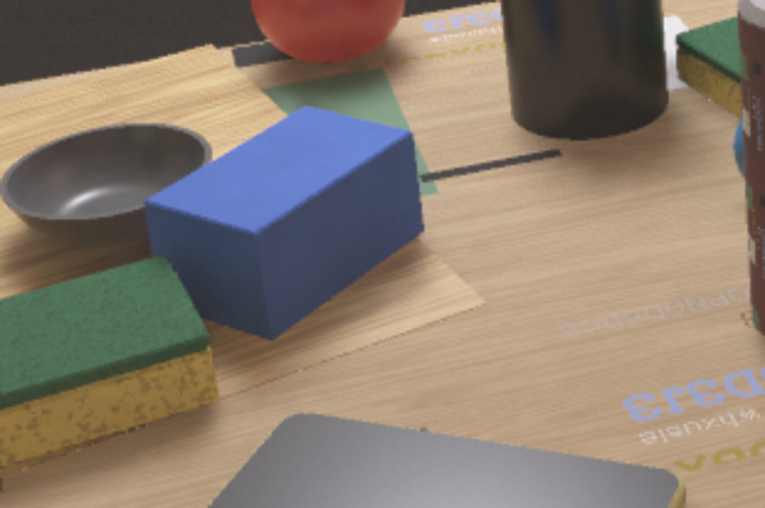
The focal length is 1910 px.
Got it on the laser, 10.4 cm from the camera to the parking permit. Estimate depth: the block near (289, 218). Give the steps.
True size ~ 10.5 cm
Edges: (183, 285), (412, 149)
Size in the image = sqrt((412 - 183)**2 + (285 - 149)**2) = 266 px
Distance = focal length * true size / size in the image = 1910 * 10.5 / 266 = 75.4 cm
